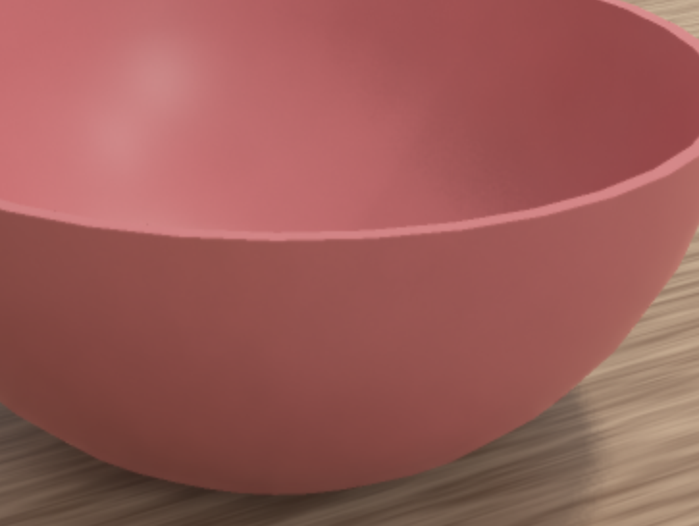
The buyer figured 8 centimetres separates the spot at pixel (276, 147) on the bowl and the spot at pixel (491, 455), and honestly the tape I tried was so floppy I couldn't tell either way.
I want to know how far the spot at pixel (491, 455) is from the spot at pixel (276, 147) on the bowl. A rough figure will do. The direct distance between the spot at pixel (276, 147) on the bowl and the spot at pixel (491, 455) works out to 10 centimetres.
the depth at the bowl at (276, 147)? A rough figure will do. The distance from the camera to the bowl at (276, 147) is 48 centimetres.
